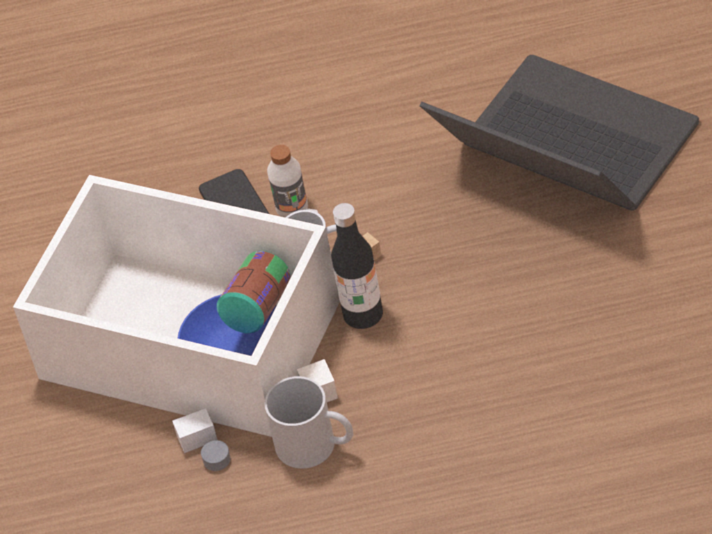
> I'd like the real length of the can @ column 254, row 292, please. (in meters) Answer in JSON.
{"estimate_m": 0.13}
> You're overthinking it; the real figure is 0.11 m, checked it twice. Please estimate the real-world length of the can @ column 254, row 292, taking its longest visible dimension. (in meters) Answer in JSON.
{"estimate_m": 0.11}
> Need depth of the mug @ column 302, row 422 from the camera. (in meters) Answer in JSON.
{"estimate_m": 3.13}
